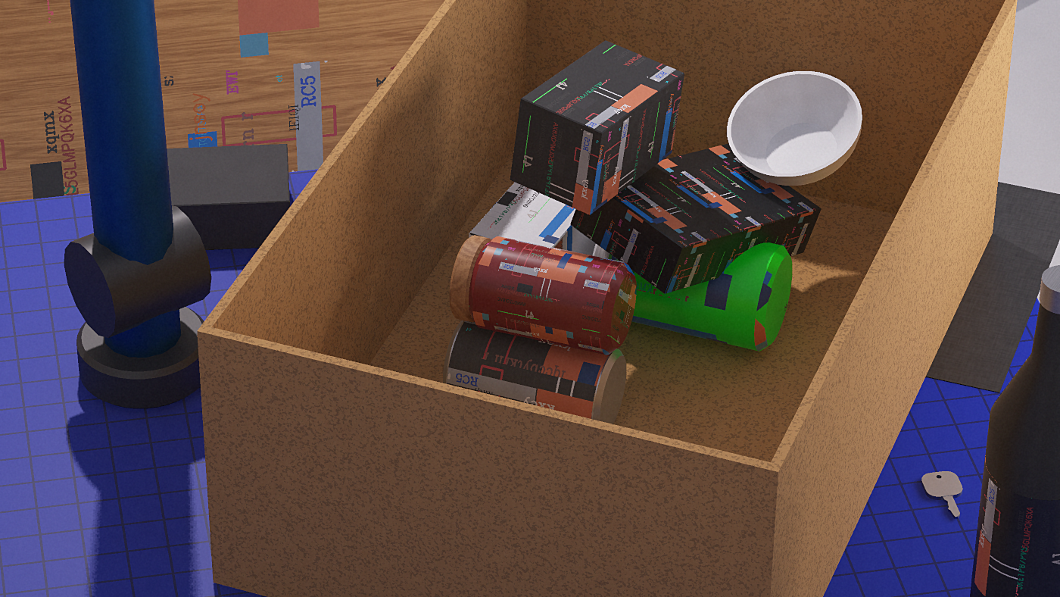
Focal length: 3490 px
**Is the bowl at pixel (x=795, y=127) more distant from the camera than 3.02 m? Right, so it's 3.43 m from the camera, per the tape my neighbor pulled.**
yes

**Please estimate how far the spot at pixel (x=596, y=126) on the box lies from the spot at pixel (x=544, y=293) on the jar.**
around 0.16 m

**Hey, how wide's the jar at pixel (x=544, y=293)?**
around 0.09 m

